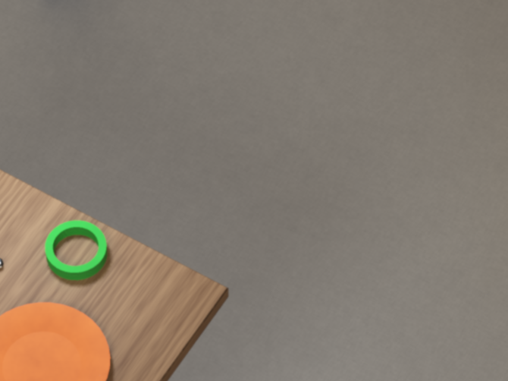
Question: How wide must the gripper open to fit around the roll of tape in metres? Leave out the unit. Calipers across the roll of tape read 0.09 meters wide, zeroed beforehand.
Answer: 0.09

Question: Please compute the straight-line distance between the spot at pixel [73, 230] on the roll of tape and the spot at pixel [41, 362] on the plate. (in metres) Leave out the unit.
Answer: 0.22

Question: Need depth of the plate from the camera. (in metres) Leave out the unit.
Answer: 3.87

